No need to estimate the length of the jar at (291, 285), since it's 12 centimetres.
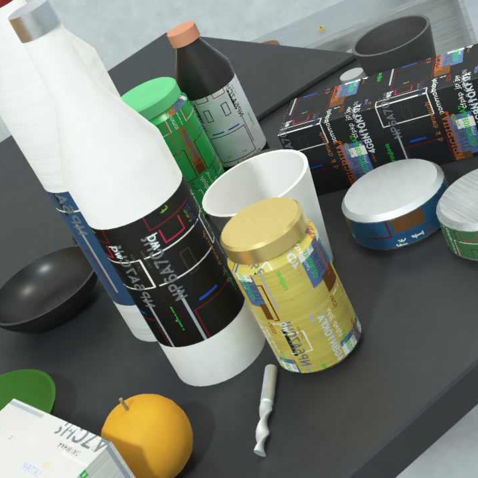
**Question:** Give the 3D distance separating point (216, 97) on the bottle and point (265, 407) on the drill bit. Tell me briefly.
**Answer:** It comes to 36.8 centimetres.

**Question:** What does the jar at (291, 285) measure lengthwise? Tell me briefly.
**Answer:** Using the given value, 12 centimetres.

